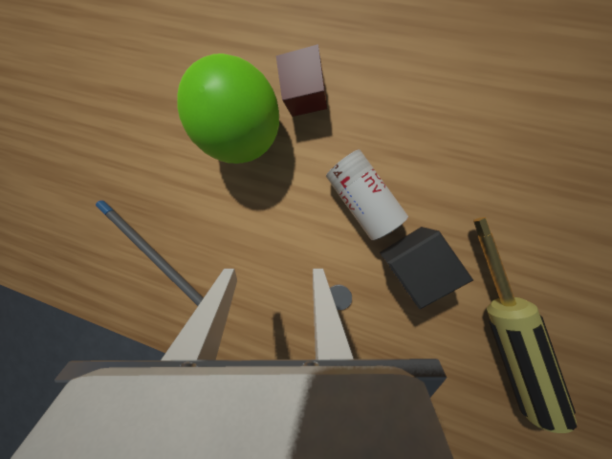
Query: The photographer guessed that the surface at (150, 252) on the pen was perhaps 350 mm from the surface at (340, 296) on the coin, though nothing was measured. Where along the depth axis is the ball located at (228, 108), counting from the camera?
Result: 109 mm
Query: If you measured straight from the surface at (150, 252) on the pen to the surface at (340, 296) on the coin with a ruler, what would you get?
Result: 153 mm
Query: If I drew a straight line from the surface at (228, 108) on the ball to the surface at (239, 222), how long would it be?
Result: 82 mm
